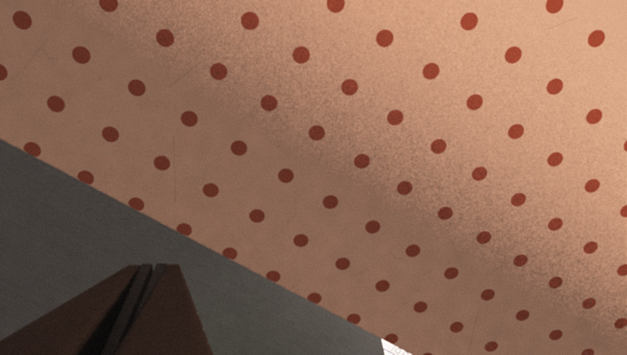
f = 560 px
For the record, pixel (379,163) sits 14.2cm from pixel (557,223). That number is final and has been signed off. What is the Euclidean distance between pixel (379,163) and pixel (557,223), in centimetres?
14.2cm
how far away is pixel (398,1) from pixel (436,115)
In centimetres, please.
Roughly 7.8cm
